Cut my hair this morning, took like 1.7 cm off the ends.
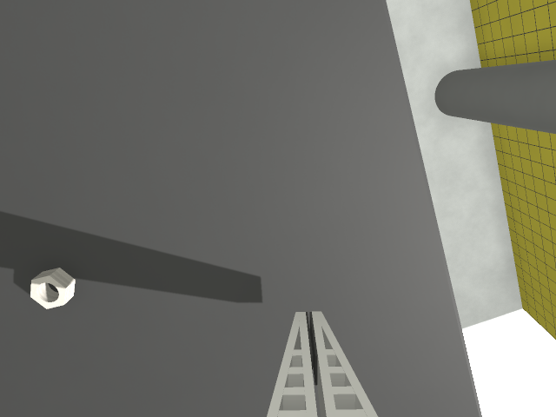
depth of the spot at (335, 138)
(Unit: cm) around 15.7 cm
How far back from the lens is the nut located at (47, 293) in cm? around 18 cm
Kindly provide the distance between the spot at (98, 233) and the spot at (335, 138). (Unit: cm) around 11.7 cm
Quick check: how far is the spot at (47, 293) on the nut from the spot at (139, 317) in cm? around 4.5 cm
